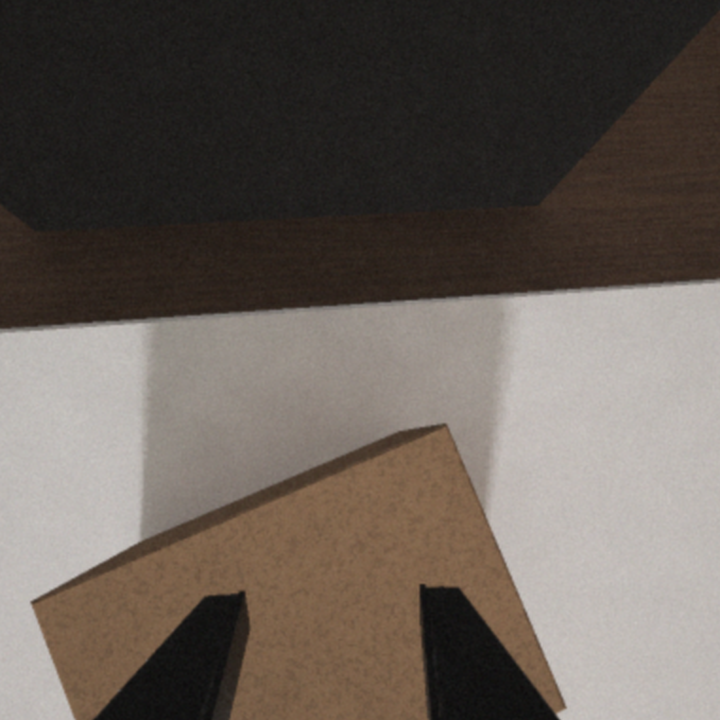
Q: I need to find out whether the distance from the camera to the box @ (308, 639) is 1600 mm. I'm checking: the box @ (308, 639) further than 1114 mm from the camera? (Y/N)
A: N.
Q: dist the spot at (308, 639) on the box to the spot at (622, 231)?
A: About 1235 mm.
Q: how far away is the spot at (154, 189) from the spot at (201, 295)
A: About 208 mm.
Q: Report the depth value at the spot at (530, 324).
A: About 268 mm.
